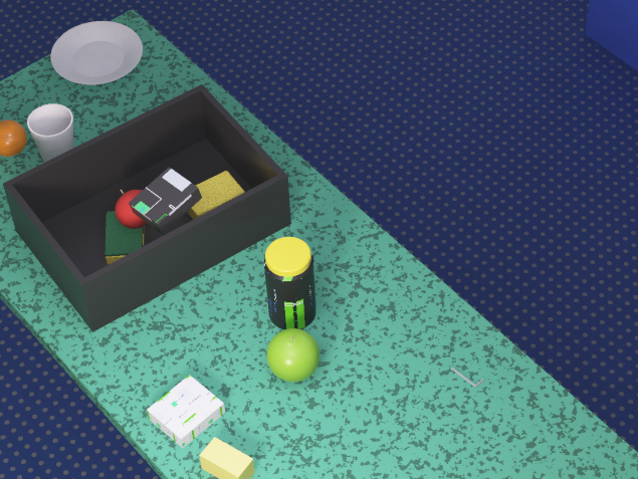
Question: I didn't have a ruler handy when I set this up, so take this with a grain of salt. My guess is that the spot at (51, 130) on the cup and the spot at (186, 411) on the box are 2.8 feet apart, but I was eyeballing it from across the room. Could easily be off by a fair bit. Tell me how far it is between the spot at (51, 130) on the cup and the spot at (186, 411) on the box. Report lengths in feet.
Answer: 2.1 feet

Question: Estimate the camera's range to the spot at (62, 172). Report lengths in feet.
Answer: 8.7 feet

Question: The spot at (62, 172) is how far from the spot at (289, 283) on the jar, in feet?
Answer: 1.5 feet

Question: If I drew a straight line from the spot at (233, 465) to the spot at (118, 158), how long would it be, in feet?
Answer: 2.1 feet

